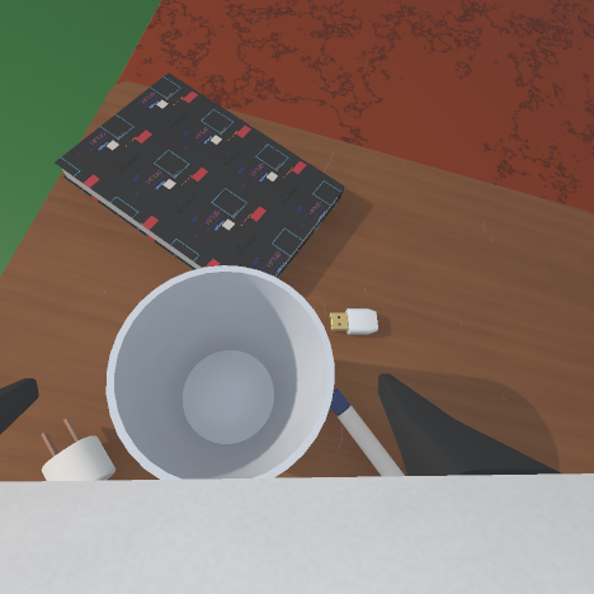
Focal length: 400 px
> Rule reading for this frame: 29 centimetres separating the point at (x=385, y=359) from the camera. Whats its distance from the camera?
29 centimetres
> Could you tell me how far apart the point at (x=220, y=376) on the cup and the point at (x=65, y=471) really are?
about 9.7 centimetres
